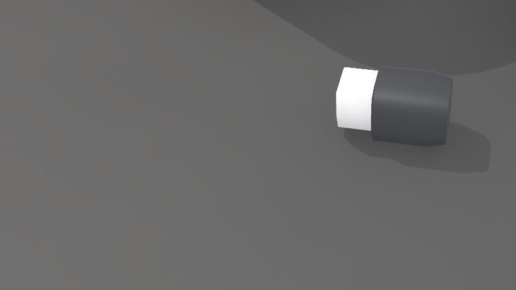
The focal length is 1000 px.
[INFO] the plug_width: 2.3 cm
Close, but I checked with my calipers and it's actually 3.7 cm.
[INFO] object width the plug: 3.7 cm
